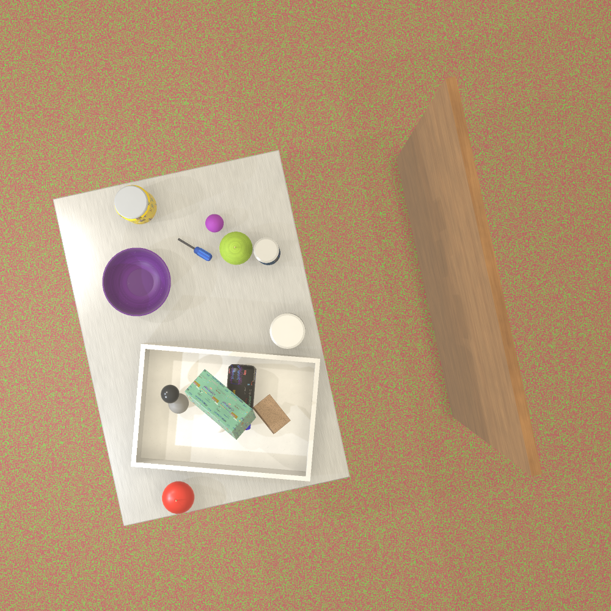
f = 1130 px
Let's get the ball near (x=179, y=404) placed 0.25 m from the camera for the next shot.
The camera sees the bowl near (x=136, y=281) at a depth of 2.45 m.
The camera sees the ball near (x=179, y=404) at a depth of 2.41 m.
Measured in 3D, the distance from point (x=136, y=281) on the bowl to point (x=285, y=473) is 0.52 m.
